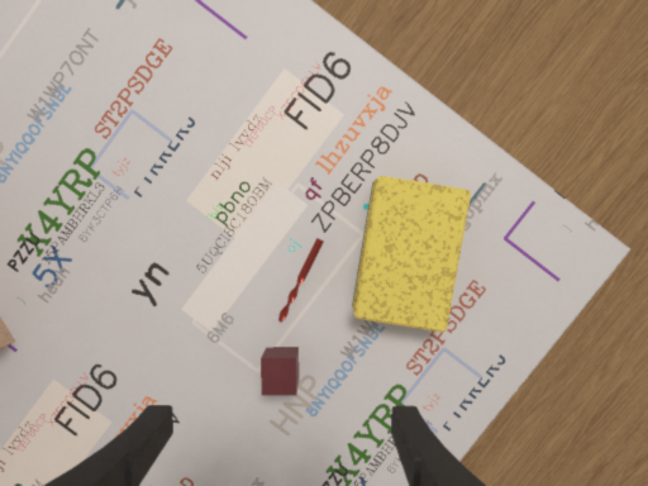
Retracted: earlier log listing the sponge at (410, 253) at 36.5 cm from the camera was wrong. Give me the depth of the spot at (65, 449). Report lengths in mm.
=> 395 millimeters
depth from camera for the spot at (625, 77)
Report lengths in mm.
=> 1252 millimeters
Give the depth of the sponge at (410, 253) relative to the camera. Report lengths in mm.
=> 344 millimeters
